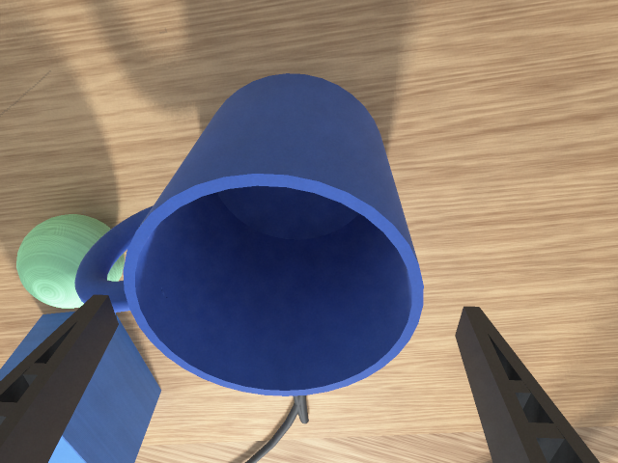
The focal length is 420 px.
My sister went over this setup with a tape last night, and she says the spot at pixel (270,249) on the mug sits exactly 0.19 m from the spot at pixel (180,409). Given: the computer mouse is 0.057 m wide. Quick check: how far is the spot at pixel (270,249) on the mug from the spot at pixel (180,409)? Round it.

0.19 m

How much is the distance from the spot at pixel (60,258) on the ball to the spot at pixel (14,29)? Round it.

0.1 m

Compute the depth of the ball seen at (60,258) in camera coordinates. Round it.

That's 0.19 m.

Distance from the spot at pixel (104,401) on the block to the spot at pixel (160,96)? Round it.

I get 0.18 m.

